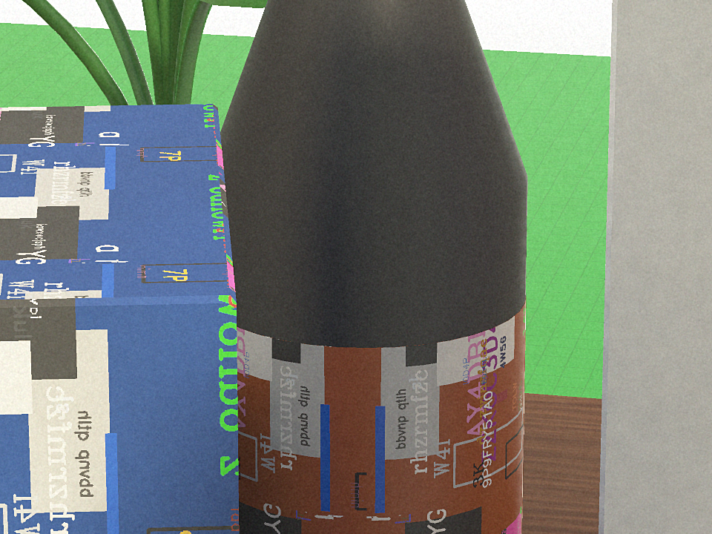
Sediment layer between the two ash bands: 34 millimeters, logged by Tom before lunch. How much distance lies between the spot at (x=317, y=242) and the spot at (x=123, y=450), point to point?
Around 169 millimeters, point to point.
